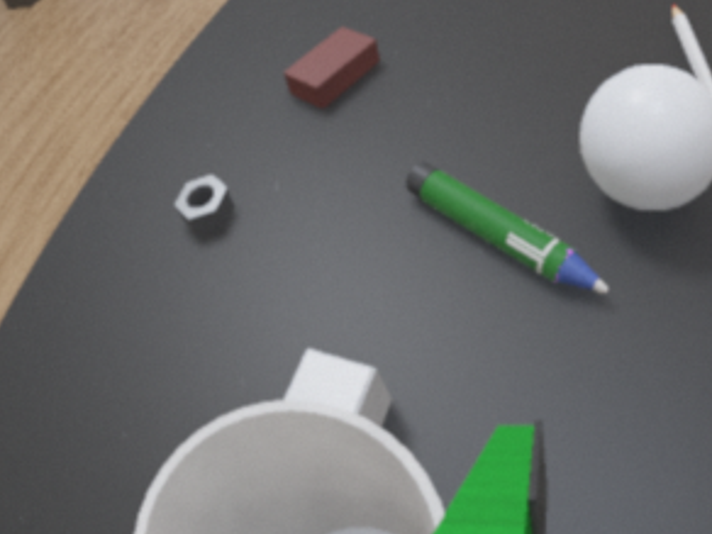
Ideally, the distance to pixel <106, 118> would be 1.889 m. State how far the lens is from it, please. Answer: about 1.84 m
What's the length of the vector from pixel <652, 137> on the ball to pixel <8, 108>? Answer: about 2.221 m
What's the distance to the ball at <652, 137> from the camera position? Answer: about 0.25 m
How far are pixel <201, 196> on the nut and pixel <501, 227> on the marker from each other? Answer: about 0.164 m
